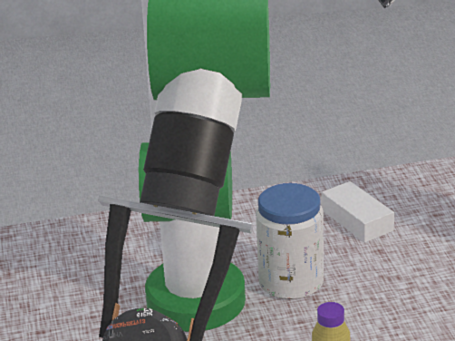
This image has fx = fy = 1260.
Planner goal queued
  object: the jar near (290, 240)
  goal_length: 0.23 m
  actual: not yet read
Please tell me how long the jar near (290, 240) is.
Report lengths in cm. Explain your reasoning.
Depth ≈ 156.6 cm
Edge pixels: (289, 183), (289, 298)
Size in pixels = 298 - 183 = 115 px
Real size = depth × size in pixels / focal length = 156.6 × 115 / 1260 = 14.3 cm
